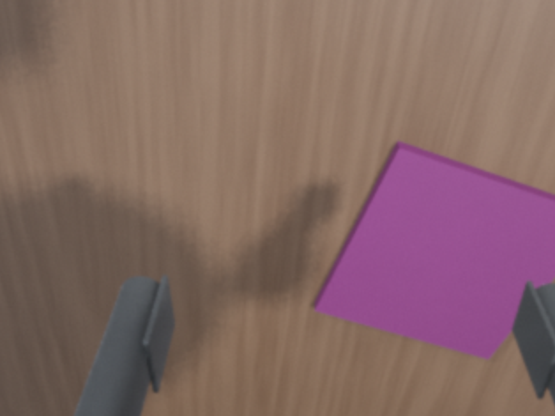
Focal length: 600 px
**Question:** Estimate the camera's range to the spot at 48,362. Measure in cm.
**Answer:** 32.6 centimeters

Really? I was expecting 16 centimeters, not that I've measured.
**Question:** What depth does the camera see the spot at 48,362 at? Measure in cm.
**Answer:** 32.6 centimeters

